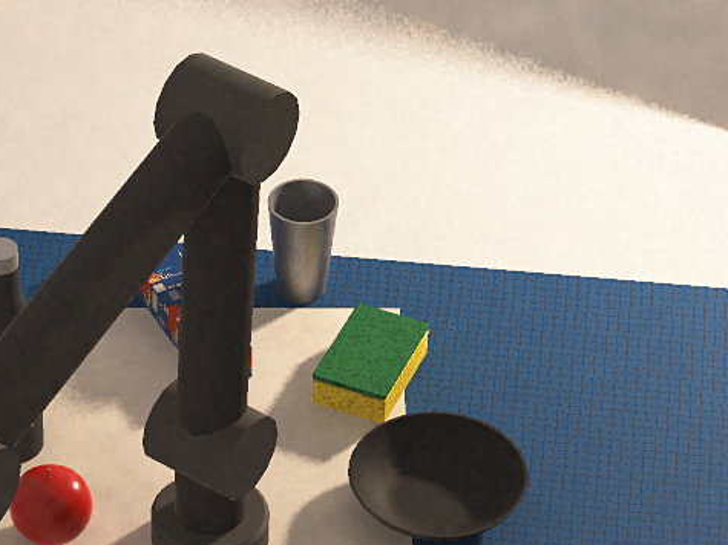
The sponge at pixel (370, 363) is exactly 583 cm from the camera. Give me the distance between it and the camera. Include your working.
Depth = 583.0 cm (from the question)
Answer: 583.0 cm
